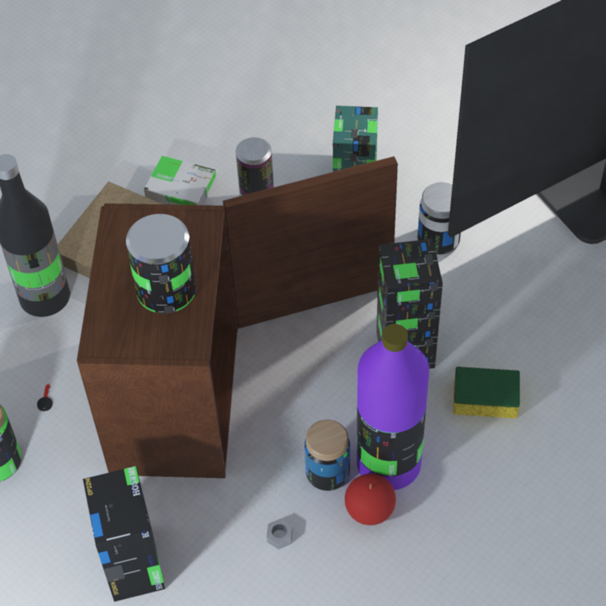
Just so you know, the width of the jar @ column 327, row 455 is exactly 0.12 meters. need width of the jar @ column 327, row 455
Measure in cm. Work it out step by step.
Physical size = 12.0 cm (from the question)
There's nothing to calculate: the width is 12.0 cm.
